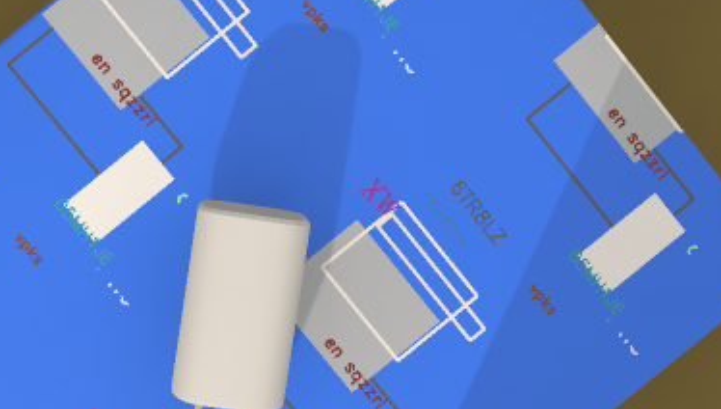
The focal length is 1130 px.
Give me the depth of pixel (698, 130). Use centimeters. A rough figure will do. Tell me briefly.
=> It's roughly 31 centimeters from the lens.
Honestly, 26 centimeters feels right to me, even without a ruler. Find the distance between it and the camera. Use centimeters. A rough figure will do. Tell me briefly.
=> 31 centimeters from the camera.
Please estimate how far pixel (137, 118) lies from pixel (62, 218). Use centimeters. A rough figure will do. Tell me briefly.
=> About 3 centimeters apart.
